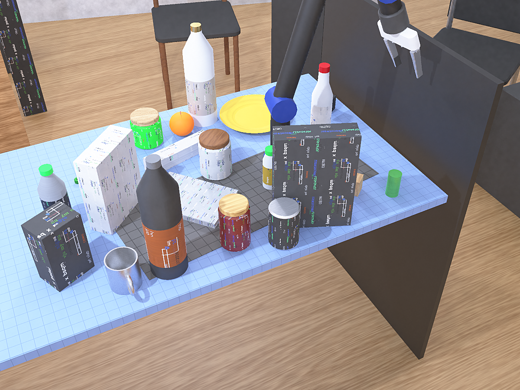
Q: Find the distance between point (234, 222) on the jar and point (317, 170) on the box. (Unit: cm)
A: Approximately 22 centimetres
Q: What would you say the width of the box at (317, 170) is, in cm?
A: Approximately 20 centimetres
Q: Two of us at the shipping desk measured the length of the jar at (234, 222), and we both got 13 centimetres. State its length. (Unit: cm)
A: 13 centimetres
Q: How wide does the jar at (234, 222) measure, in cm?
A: Approximately 7 centimetres
